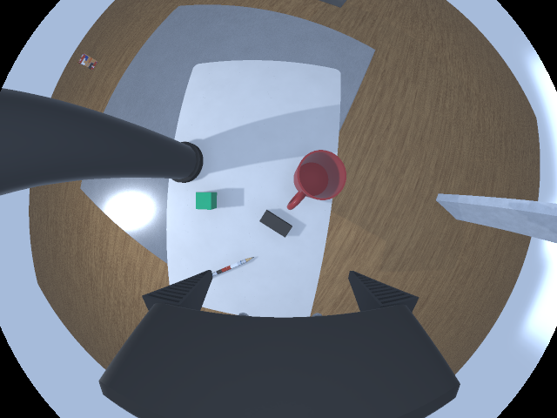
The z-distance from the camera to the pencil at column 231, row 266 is 38.6 cm.
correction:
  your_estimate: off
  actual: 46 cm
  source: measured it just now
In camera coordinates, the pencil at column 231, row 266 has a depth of 46 cm.
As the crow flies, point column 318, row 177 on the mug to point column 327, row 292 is 125 cm.
